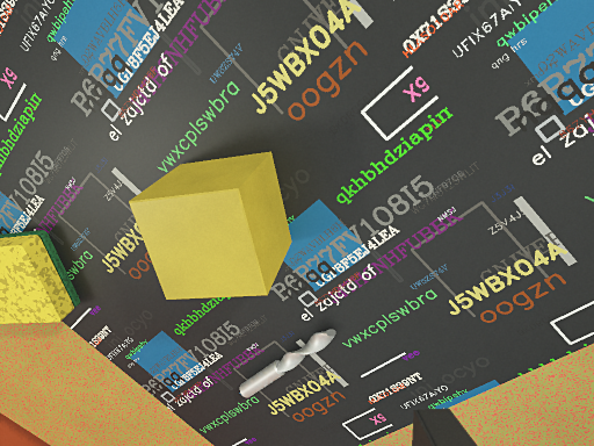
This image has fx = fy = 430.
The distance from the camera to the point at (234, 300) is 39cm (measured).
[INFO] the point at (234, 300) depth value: 39cm
